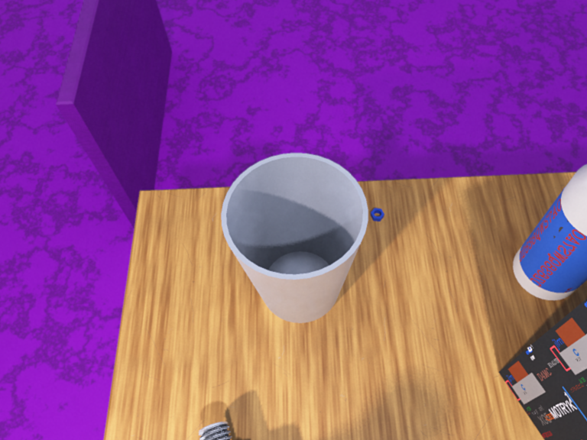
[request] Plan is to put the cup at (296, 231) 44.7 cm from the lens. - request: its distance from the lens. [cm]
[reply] 39.6
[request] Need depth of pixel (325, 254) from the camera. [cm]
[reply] 40.6
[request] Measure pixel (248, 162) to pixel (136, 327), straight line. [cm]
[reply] 123.3
